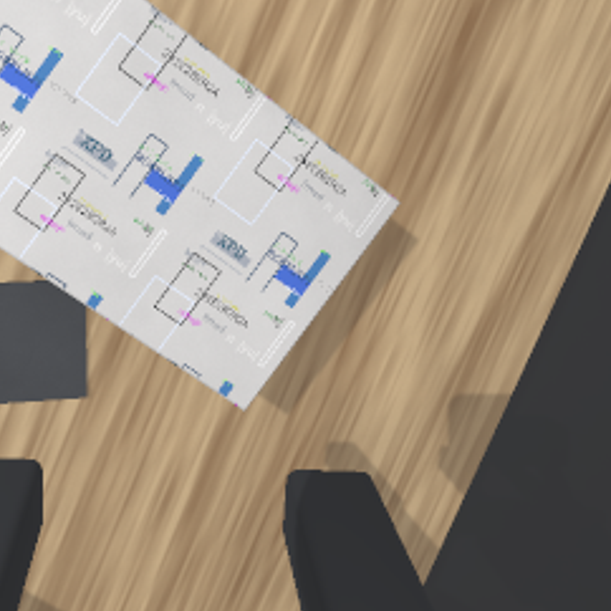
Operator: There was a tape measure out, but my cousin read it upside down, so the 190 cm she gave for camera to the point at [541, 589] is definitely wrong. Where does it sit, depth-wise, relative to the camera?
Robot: 164.9 cm
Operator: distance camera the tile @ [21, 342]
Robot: 24.8 cm
